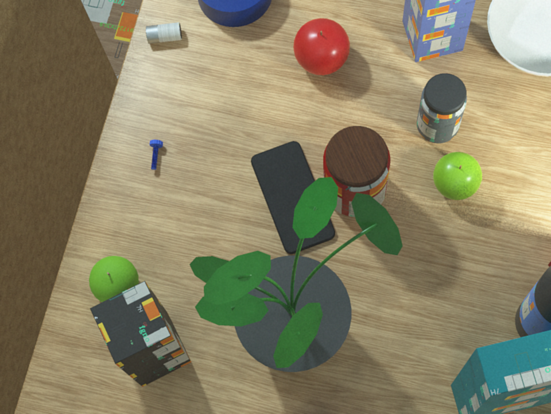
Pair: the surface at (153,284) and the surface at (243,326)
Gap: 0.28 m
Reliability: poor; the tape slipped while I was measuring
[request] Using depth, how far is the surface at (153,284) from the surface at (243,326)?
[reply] 0.21 m
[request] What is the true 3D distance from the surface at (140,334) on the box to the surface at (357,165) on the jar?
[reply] 0.35 m
